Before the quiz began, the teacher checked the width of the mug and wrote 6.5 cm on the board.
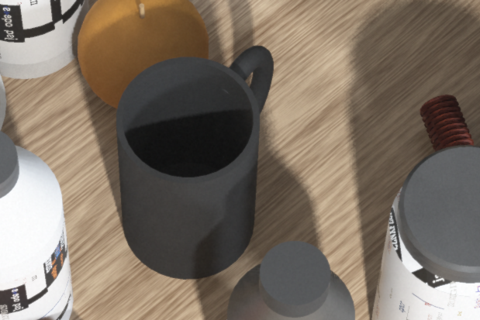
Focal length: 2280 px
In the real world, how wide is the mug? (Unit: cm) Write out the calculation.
Real span: about 6.5 cm (as stated)
So the width is 6.5 cm.
